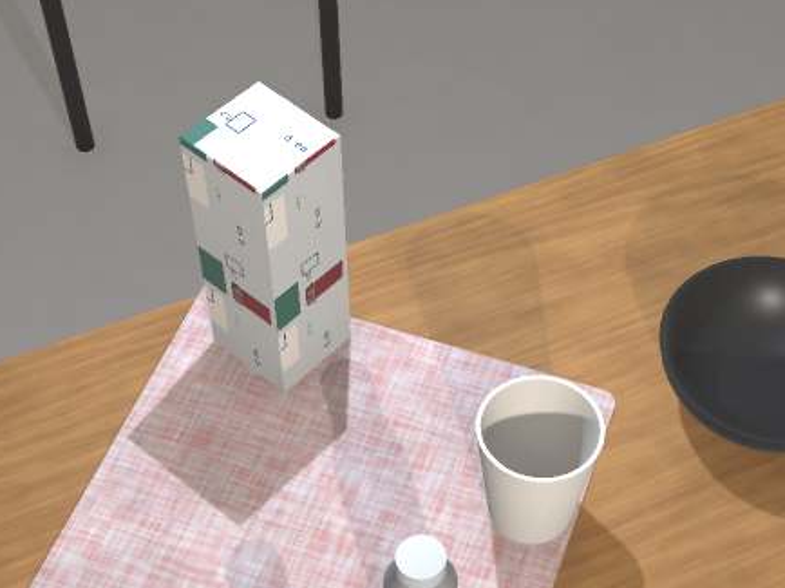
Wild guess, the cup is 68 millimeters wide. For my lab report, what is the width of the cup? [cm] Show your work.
Distance ≈ 95.7 cm
Endpoints: (482, 468), (601, 448)
Size in pixels = √((601 - 482)² + (468 - 448)²) = 121 px
Focal length ≈ 1530 px
Physical size = distance × size in pixels / focal length = 95.7 × 121 / 1530 = 7.6 cm
